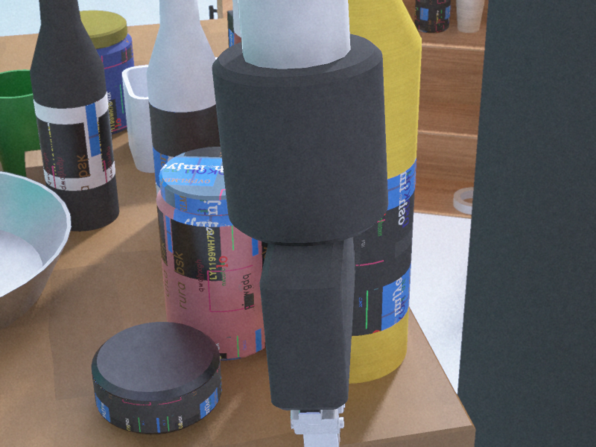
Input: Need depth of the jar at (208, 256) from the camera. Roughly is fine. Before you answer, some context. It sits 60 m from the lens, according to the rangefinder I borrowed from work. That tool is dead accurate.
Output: It looks closer to 0.71 m, so I'd double-check that 60 m.
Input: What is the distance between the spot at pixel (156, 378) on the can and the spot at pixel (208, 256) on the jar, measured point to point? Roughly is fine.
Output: Close to 0.09 m.
